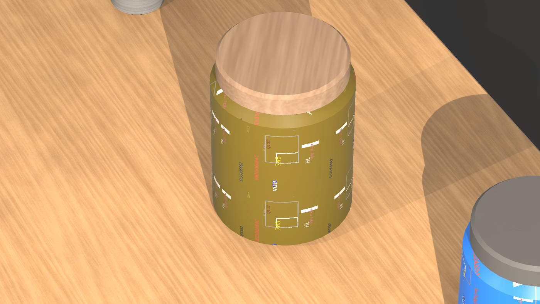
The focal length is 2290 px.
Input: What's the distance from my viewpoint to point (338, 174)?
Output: 1.32 m
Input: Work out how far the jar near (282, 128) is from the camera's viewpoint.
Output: 1.28 m
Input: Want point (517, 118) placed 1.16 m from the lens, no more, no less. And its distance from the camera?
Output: 1.94 m
